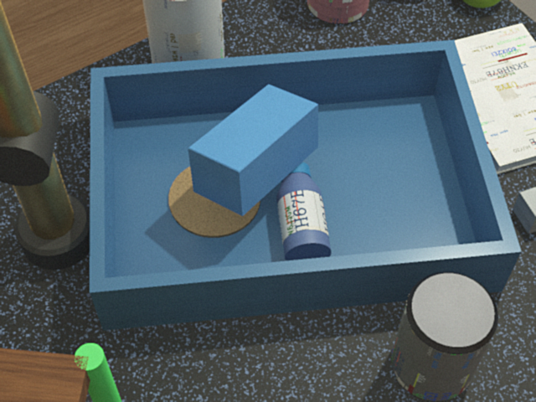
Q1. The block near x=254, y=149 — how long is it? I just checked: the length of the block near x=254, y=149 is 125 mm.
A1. 125 mm

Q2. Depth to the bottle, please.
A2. 745 mm

